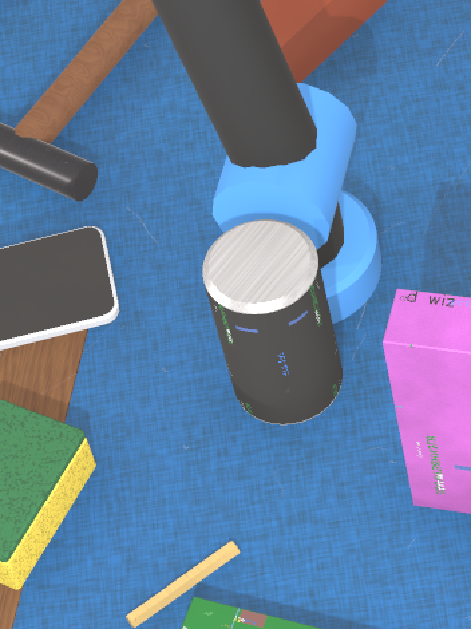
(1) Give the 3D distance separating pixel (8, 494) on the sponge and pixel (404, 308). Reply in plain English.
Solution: About 27 centimetres, straight-line.
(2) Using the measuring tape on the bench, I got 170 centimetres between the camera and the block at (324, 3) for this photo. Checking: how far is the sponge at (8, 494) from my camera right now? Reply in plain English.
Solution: The depth is 151 centimetres.
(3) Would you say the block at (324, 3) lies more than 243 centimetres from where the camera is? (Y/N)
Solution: N.
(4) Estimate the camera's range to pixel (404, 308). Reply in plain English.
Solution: The depth is 138 centimetres.
